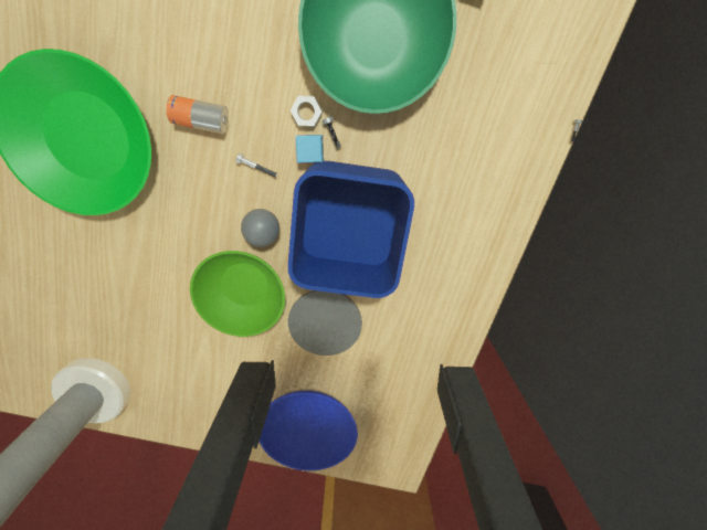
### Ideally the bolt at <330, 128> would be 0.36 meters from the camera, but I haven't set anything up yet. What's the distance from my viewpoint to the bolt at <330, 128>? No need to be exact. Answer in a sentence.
The z-distance from the camera to the bolt at <330, 128> is 0.37 meters.

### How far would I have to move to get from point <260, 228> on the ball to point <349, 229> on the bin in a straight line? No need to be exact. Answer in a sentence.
Taking depth into account, point <260, 228> on the ball and point <349, 229> on the bin are 0.1 meters apart.

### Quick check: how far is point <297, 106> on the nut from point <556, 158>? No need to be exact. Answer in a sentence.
Taking depth into account, point <297, 106> on the nut and point <556, 158> are 0.26 meters apart.

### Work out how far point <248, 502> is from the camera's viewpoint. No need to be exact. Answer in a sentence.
Seen from the camera, point <248, 502> lies at a depth of 1.85 meters.

